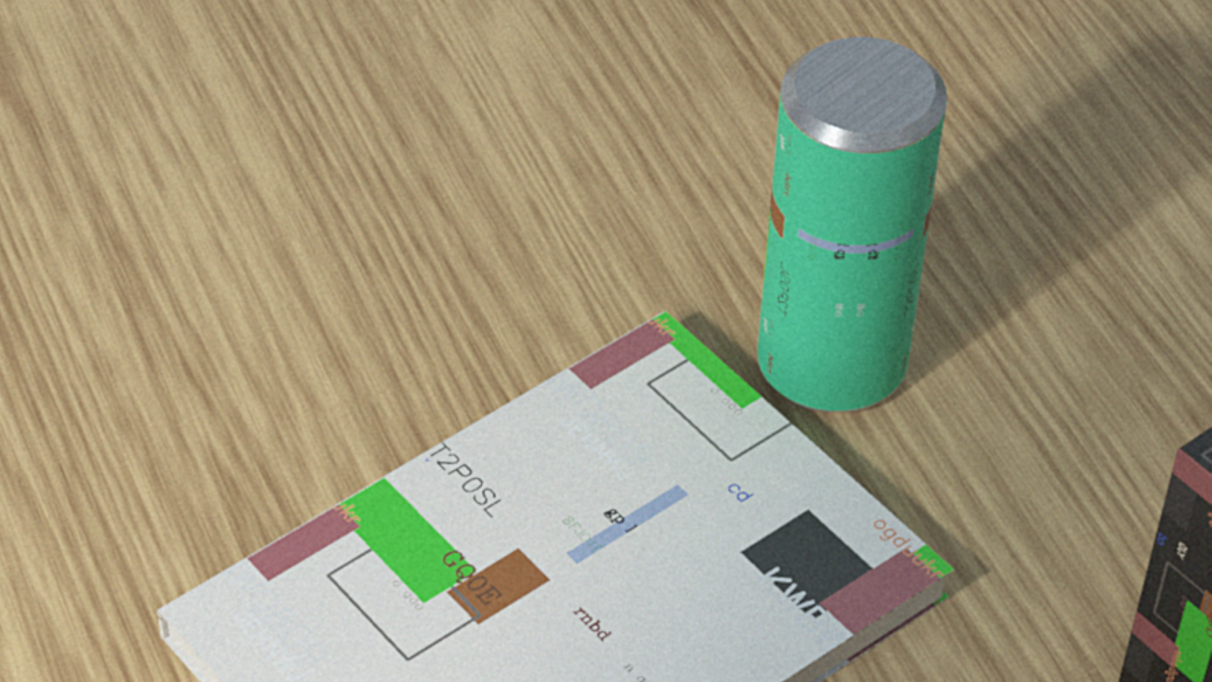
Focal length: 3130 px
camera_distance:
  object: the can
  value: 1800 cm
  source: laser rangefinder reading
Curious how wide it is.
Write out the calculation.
1800 cm can't be right, so I'll go by the picture.
Depth ≈ 103.4 cm
Edge pixels: (770, 213), (926, 235)
Span in pixels = √((926 - 770)² + (235 - 213)²) = 158 px
Real span = depth · span in pixels / focal length = 103.4 · 158 / 3130 = 5.2 cm
